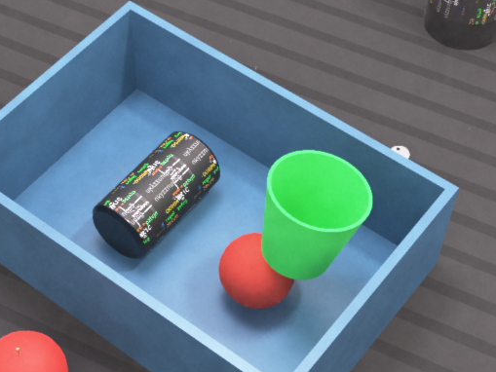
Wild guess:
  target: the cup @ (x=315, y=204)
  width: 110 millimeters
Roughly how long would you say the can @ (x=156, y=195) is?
The overall length of the can @ (x=156, y=195) works out to 134 millimeters.

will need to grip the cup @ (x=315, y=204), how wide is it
The cup @ (x=315, y=204) measures 84 millimeters across.

